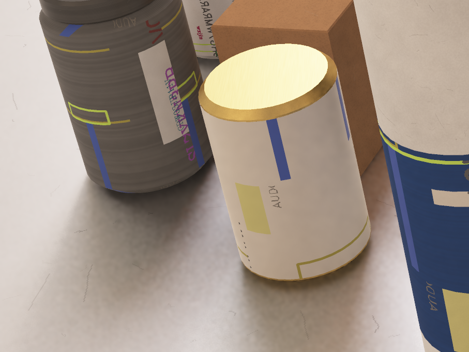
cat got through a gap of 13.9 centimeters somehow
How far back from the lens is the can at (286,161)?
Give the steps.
Actual size ≈ 12.7 cm
Edge pixels: (258, 47), (318, 277)
Size in pixels = √((318 - 258)² + (277 - 47)²) = 238 px
Focal length ≈ 1840 px
Distance from the camera = focal length · actual size / size in pixels = 1840 · 12.7 / 238 = 98.2 cm
